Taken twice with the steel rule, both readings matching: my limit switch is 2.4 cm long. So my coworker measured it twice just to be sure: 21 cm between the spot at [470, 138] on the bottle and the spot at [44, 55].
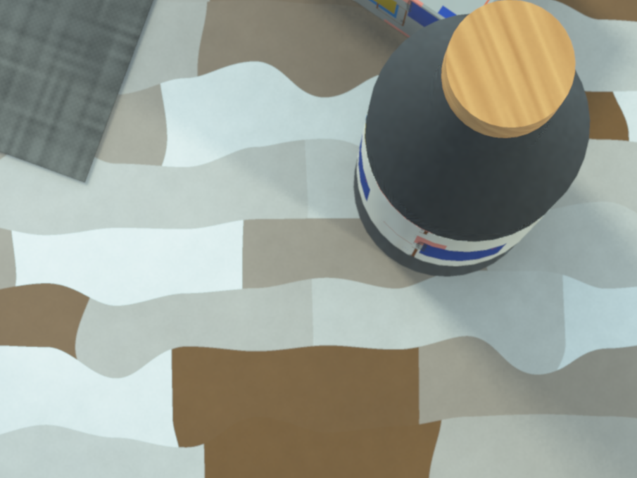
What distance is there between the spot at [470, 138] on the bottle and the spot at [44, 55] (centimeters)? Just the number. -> 21
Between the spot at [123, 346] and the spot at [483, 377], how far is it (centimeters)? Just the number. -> 10.2
